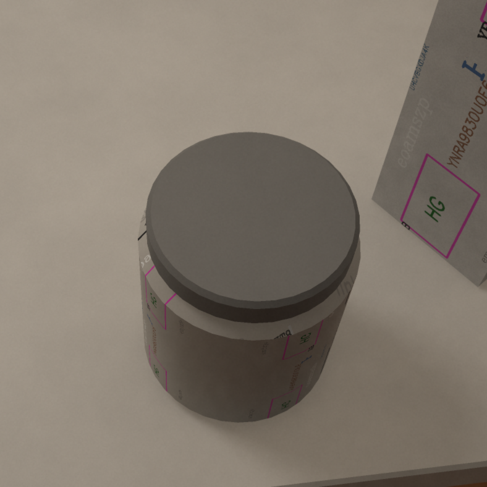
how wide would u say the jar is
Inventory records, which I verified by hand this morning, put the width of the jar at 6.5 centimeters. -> 6.5 centimeters
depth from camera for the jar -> Approximately 24.1 centimeters
